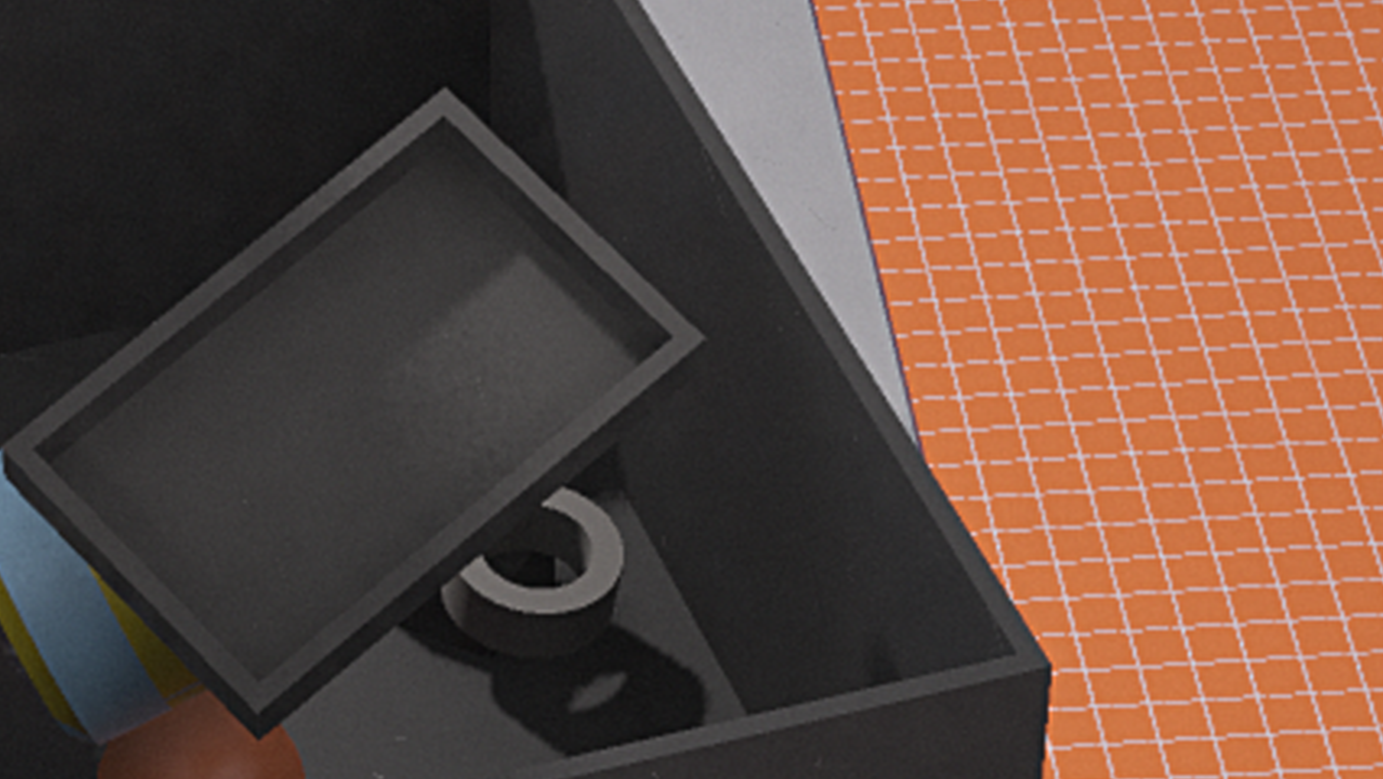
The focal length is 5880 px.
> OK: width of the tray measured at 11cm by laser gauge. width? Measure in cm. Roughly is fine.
11cm.
